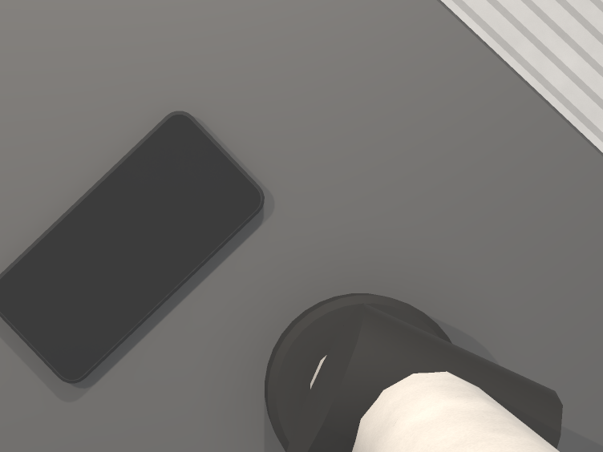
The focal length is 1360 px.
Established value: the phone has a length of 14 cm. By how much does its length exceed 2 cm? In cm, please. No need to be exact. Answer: 12
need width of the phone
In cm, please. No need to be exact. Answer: 7
